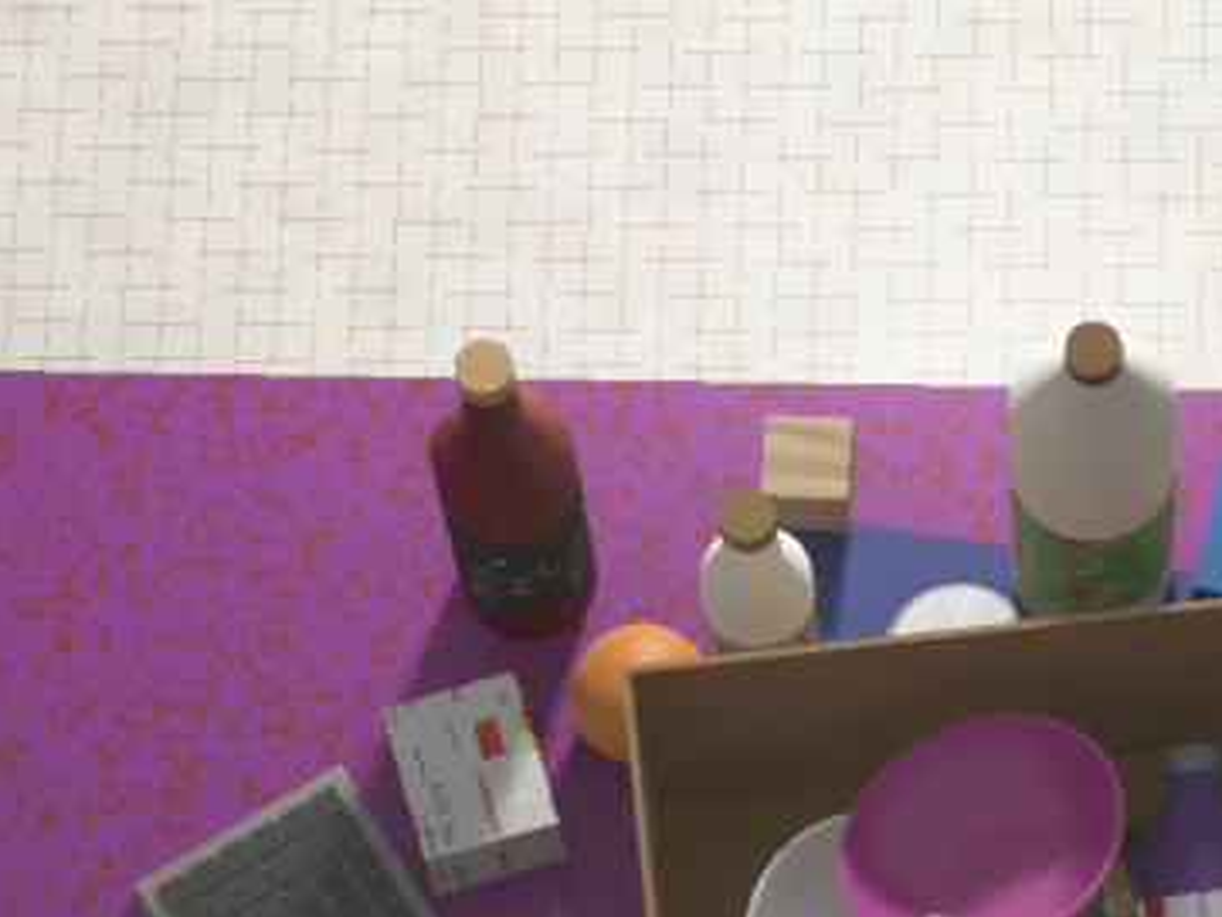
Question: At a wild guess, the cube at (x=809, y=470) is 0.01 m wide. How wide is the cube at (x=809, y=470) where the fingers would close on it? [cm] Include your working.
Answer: Distance from the camera ≈ 361.3 cm
Edges: (765, 471), (853, 475)
Size in the image = √((853 − 765)² + (475 − 471)²) = 88 px
Focal length ≈ 6620 px
Physical size = distance from the camera × size in the image / focal length = 361.3 × 88 / 6620 = 4.8 cm
